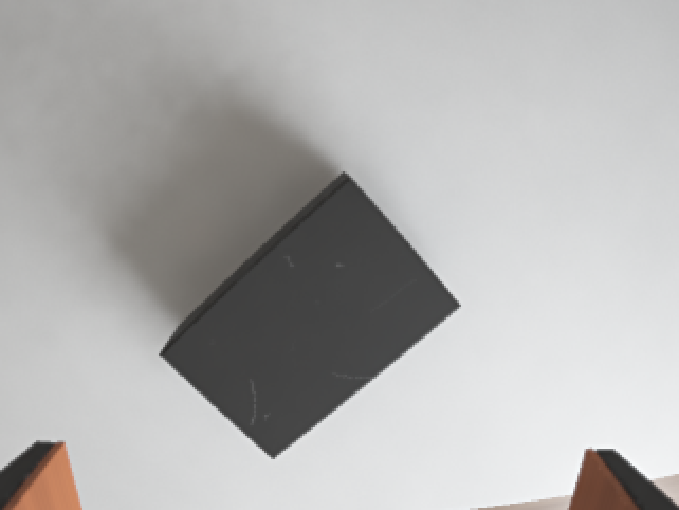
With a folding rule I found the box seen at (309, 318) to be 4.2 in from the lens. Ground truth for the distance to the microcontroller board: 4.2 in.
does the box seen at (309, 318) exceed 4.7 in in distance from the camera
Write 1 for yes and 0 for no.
0
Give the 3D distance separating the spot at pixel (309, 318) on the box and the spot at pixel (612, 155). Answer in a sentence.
The straight-line distance between the spot at pixel (309, 318) on the box and the spot at pixel (612, 155) is 3.4 in.
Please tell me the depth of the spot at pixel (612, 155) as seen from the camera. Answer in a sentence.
Seen from the camera, the spot at pixel (612, 155) lies at a depth of 4.8 in.
